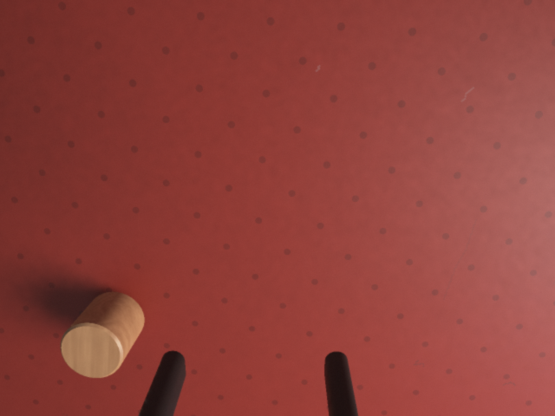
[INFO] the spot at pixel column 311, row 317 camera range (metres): 0.247
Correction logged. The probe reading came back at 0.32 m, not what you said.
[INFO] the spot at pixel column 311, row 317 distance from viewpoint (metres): 0.32
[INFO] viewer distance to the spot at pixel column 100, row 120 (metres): 0.287
